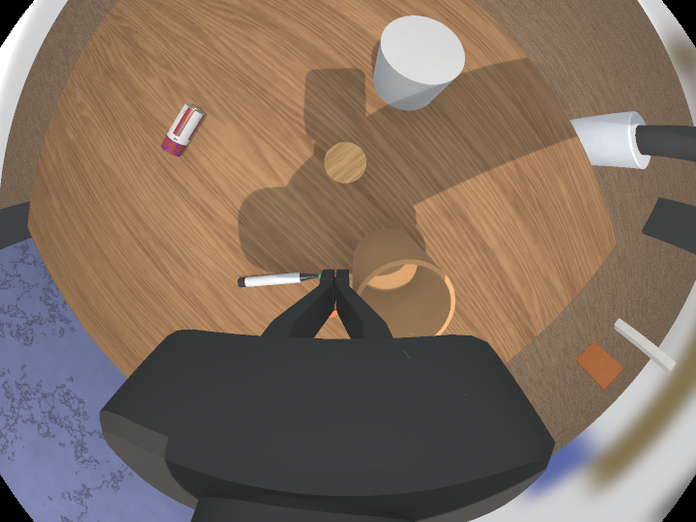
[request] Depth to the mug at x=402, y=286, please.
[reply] around 250 millimetres
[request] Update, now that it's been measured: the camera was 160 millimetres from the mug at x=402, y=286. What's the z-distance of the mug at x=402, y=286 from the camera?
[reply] 160 millimetres
